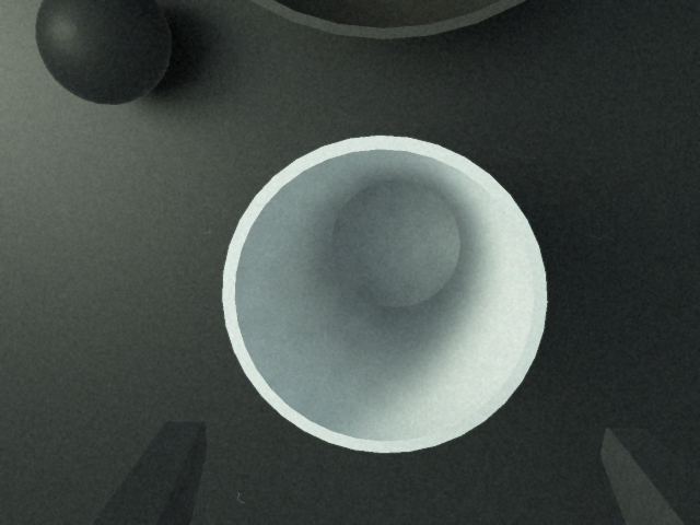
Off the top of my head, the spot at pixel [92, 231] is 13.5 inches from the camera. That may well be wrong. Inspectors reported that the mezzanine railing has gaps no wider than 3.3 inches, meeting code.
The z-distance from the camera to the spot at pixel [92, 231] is 10.2 inches.
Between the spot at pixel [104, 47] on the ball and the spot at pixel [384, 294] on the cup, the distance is 4.9 inches.
